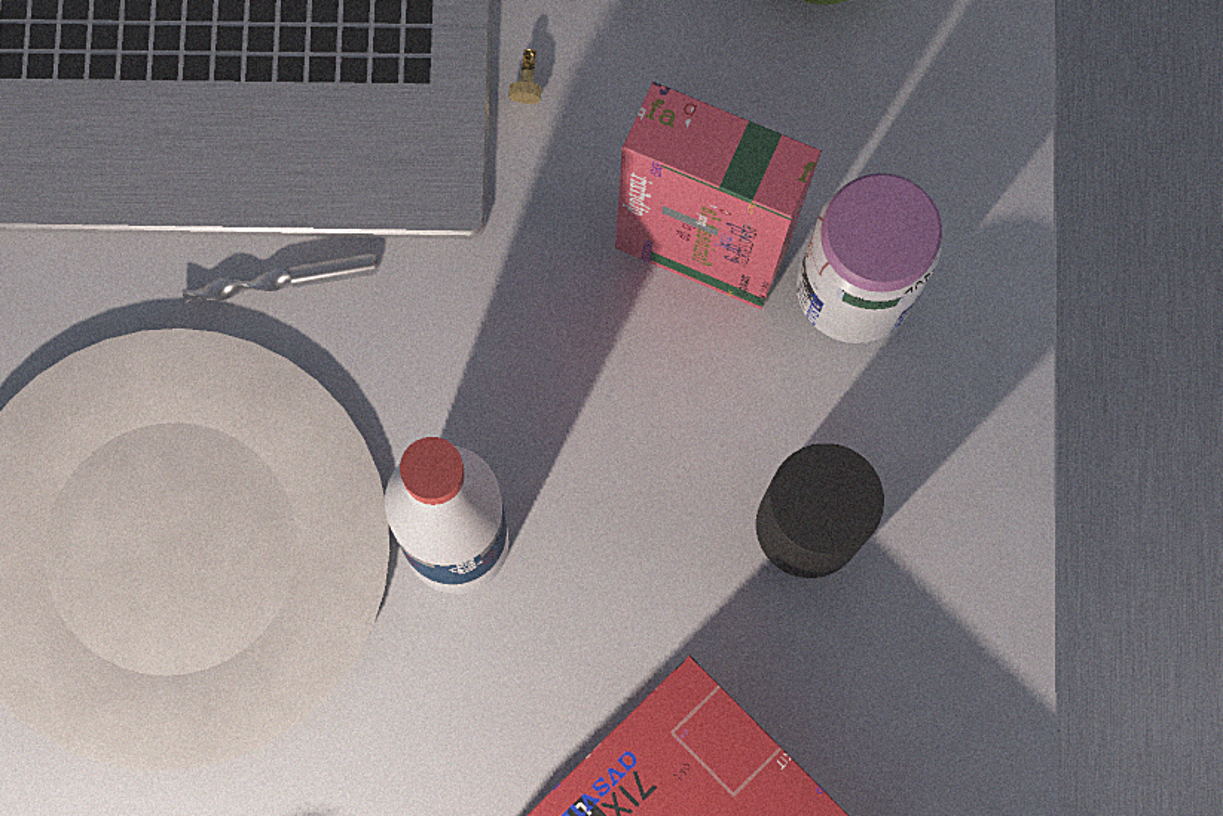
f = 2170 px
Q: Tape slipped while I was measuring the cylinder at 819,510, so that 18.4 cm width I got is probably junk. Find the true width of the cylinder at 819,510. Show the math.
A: Distance ≈ 115.5 cm
Edges: (769, 486), (870, 536)
Span in pixels = √((870 − 769)² + (536 − 486)²) = 113 px
Physical span = distance × span in pixels ÷ focal length = 115.5 × 113 ÷ 2170 = 6.0 cm
